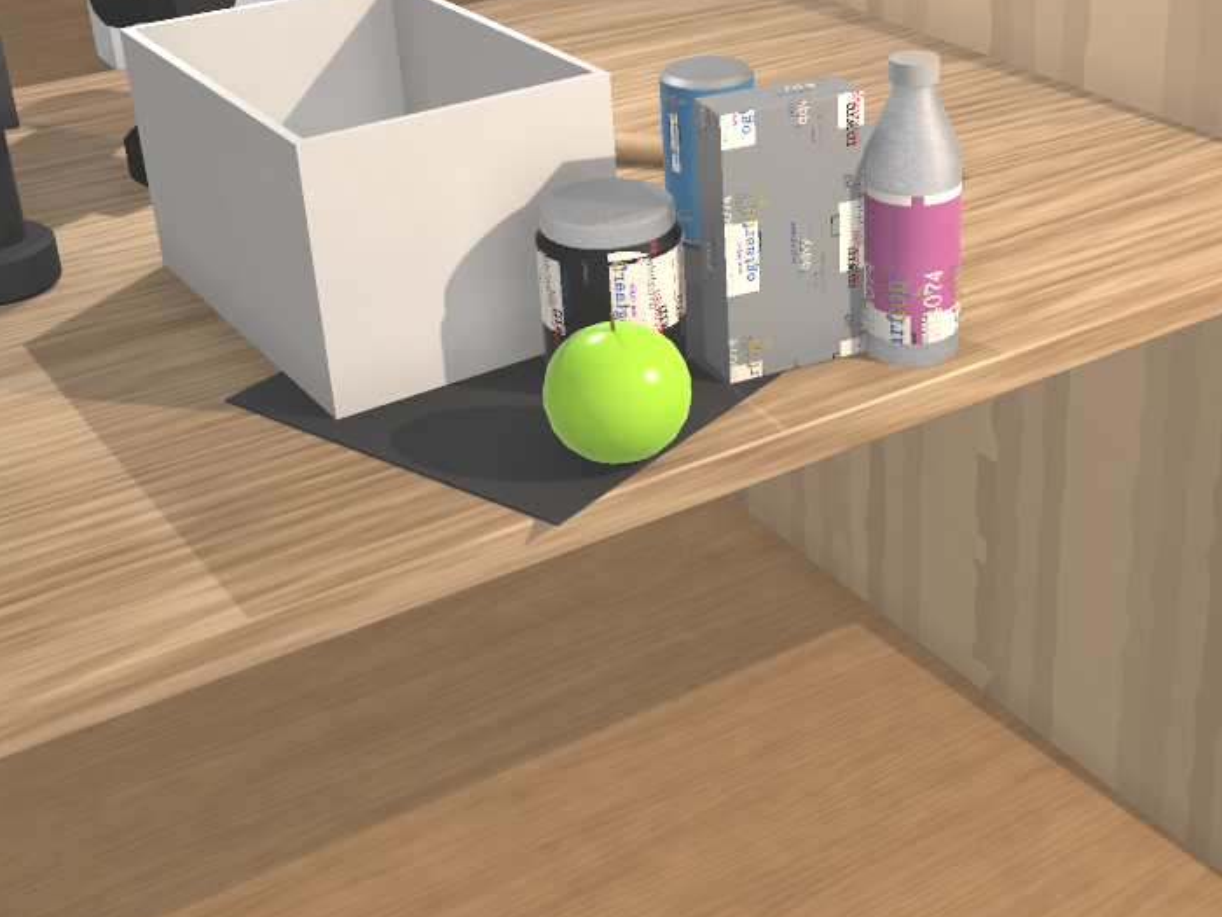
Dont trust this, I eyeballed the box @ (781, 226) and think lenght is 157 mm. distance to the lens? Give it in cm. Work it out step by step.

True size: about 17.3 cm
Edges: (777, 85), (791, 367)
Size in the image = sqrt((791 - 777)^2 + (367 - 85)^2) = 282 px
Focal length: about 1800 px
Distance from the camera = focal length * true size / size in the image = 1800 * 17.3 / 282 = 110.4 cm
